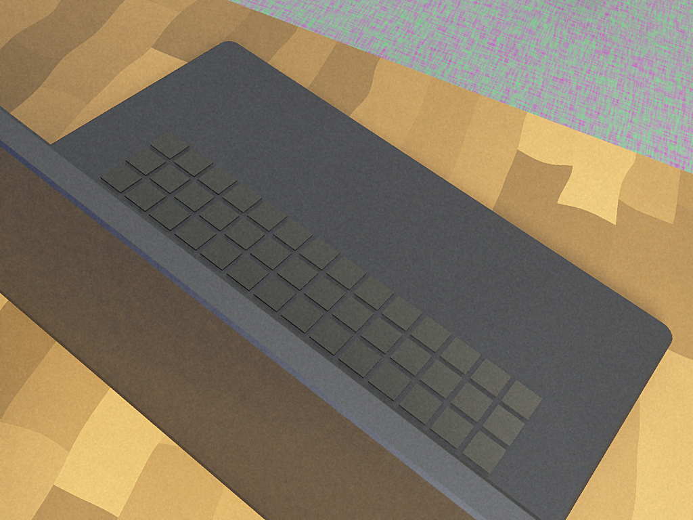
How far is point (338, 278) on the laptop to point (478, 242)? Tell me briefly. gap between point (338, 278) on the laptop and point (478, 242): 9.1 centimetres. Measured point to point, point (338, 278) on the laptop and point (478, 242) are 9.1 centimetres apart.
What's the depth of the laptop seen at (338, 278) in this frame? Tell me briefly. The distance between the lens and the laptop seen at (338, 278) is 44.1 centimetres.
